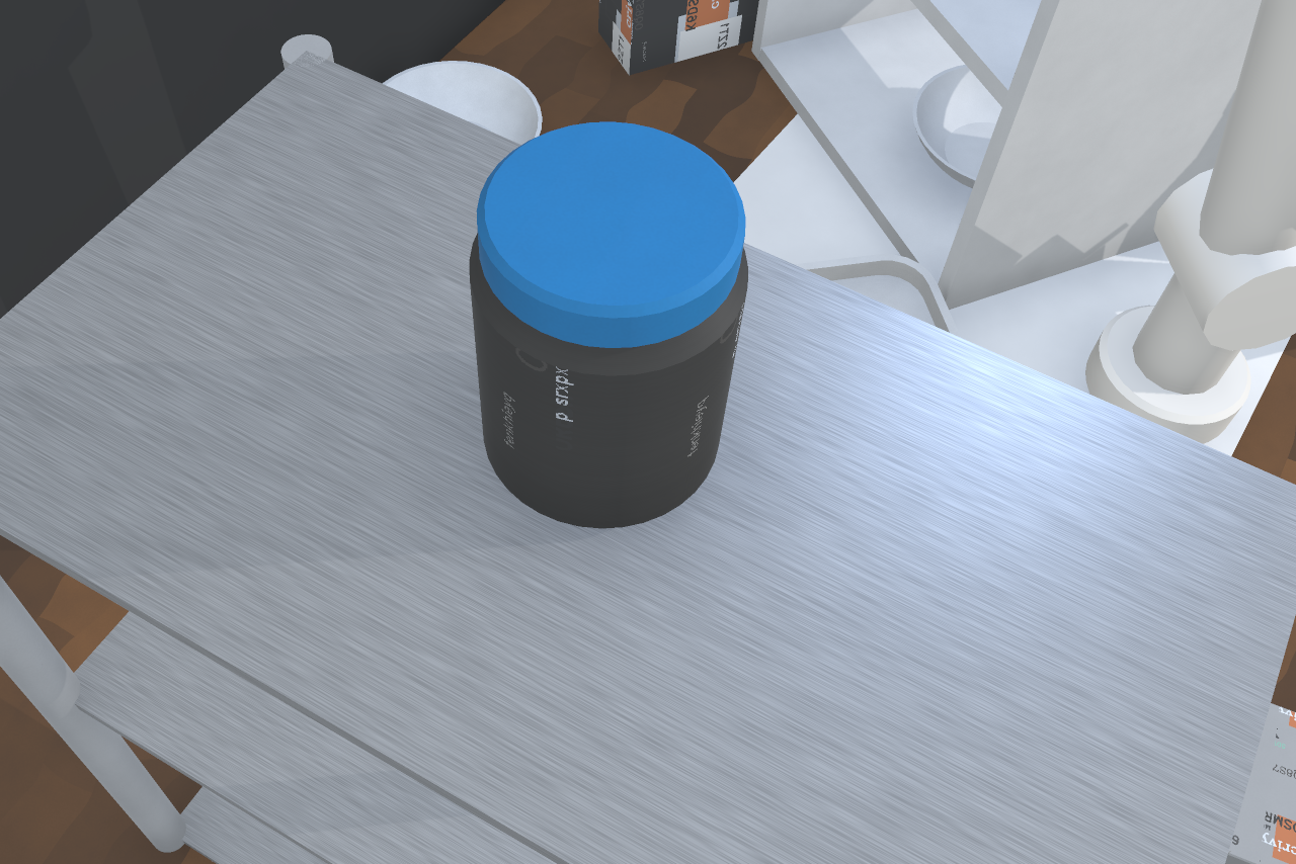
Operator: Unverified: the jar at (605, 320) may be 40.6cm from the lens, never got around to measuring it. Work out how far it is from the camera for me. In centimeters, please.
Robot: 29.2cm
